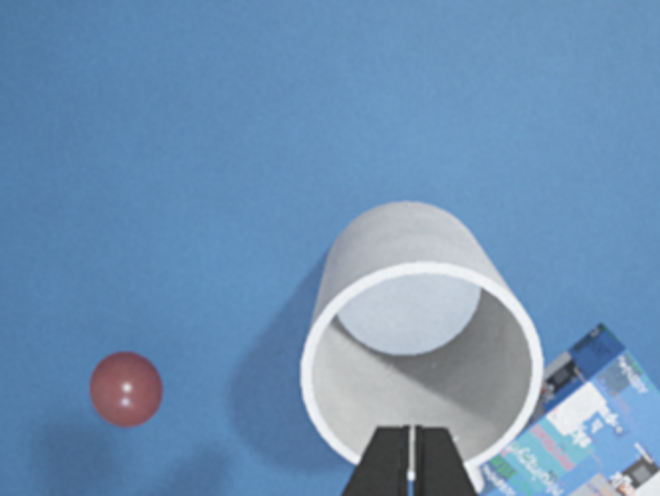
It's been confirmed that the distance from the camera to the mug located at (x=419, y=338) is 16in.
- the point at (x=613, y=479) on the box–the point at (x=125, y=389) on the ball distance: 12.8in.
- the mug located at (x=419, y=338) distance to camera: 16in.
